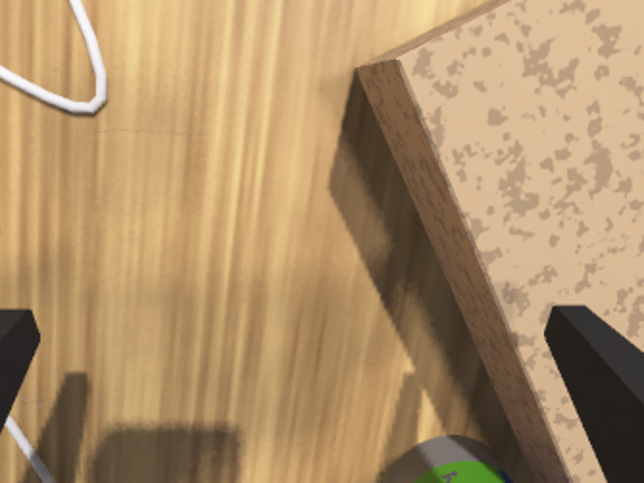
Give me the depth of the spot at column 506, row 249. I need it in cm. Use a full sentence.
The range from the camera to the spot at column 506, row 249 is 13 centimetres.
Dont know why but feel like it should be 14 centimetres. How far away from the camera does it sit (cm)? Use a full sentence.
The spot at column 506, row 249 sits 13 centimetres from the camera.
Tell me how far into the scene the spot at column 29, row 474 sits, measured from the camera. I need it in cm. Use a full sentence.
The camera is separated from the spot at column 29, row 474 by 19.7 centimetres.
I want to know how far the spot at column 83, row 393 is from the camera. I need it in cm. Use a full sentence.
The spot at column 83, row 393 sits 19 centimetres from the camera.
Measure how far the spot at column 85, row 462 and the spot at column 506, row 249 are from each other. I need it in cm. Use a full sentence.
The vector from the spot at column 85, row 462 to the spot at column 506, row 249 has a length of 17.1 centimetres.
